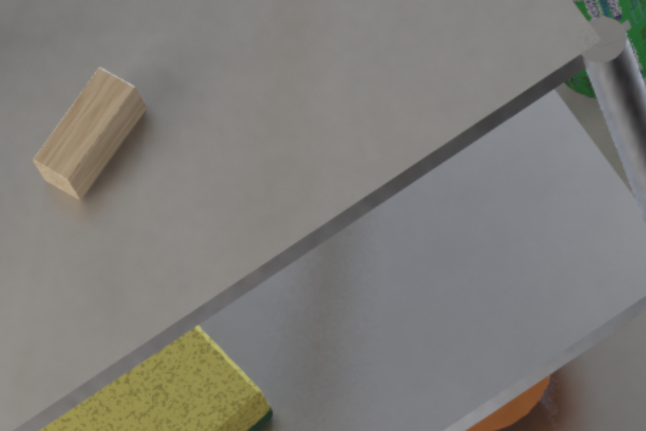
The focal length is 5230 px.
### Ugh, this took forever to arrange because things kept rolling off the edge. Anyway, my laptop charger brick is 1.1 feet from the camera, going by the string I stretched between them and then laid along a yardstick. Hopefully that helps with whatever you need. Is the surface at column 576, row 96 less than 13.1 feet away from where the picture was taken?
yes

